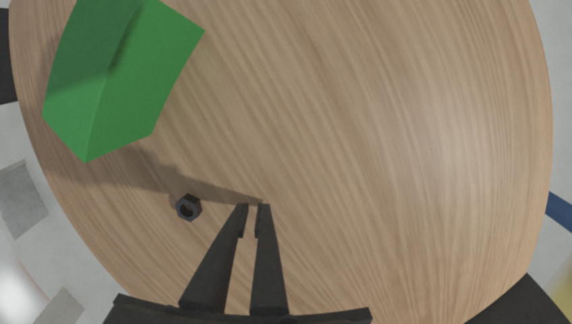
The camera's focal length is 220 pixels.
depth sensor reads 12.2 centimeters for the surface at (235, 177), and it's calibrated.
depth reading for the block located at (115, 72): 5.6 centimeters.
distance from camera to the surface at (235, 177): 12.2 centimeters.
